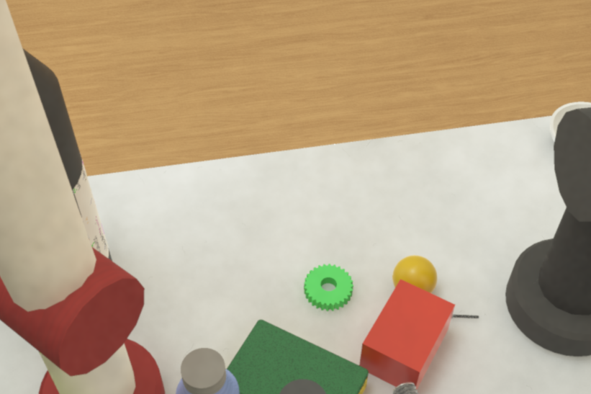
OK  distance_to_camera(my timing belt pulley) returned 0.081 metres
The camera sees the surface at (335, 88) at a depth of 1.998 metres.
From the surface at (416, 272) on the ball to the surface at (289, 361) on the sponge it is 0.136 metres.
